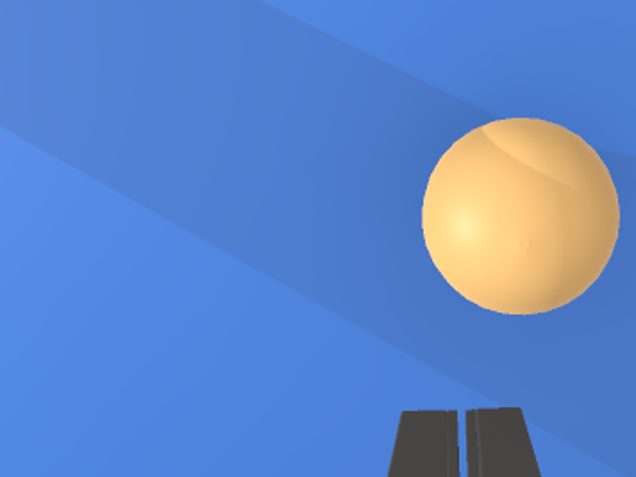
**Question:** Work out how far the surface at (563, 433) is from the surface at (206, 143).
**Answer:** The direct distance between the surface at (563, 433) and the surface at (206, 143) works out to 4.5 inches.

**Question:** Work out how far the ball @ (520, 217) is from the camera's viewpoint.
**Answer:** The z-distance from the camera to the ball @ (520, 217) is 8.7 inches.

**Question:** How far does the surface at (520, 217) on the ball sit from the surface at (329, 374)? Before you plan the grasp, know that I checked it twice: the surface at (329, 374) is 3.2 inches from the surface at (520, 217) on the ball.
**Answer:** Between the surface at (520, 217) on the ball and the surface at (329, 374), the distance is 3.2 inches.

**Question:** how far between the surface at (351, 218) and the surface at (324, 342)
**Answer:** The 3D distance between the surface at (351, 218) and the surface at (324, 342) comes to 1.3 inches.

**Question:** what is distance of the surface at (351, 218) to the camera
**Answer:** Relative to the camera, the surface at (351, 218) sits at a depth of 10.6 inches.

